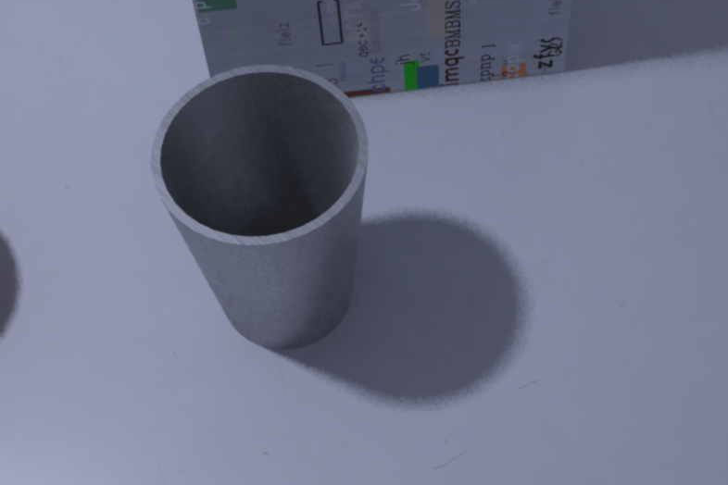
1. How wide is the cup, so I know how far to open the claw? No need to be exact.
about 0.07m
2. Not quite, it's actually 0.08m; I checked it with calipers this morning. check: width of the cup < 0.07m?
no
